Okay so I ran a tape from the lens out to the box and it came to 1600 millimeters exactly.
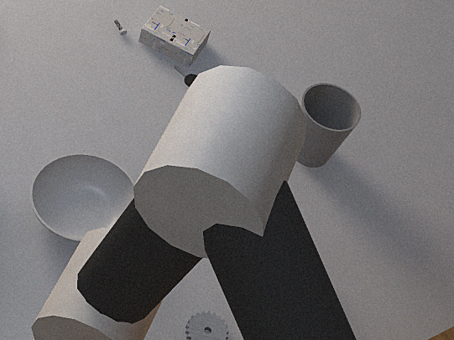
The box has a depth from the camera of 1600 millimeters.
